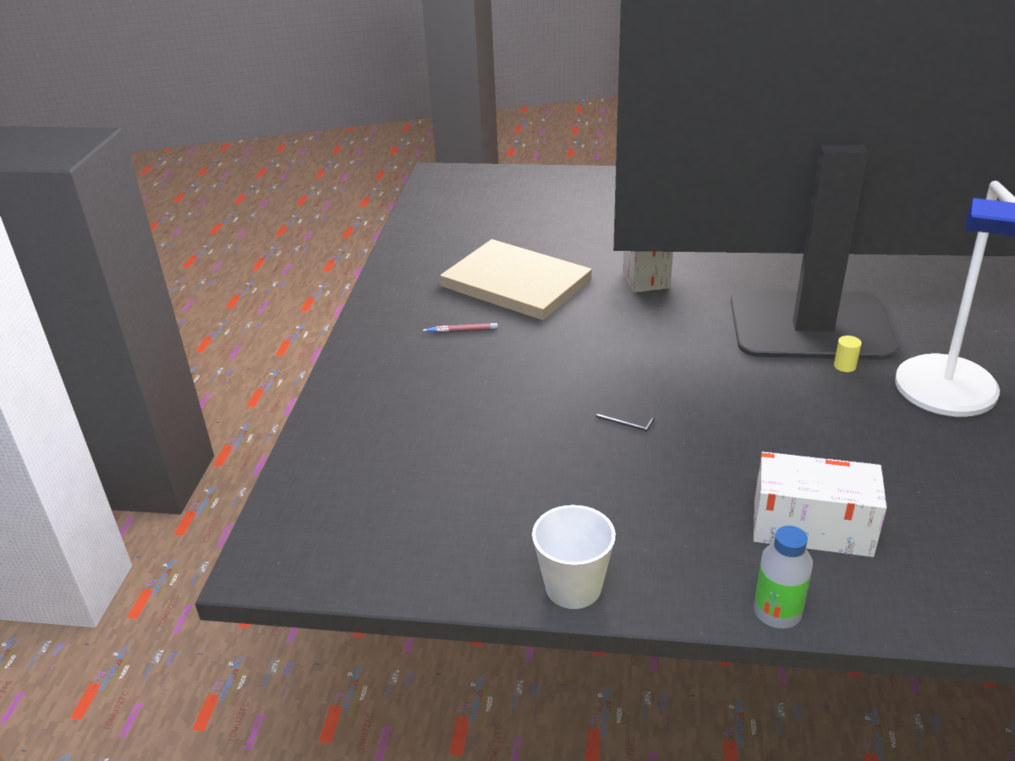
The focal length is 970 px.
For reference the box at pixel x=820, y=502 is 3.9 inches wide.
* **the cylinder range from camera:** 38.9 inches
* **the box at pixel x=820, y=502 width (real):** 3.9 inches
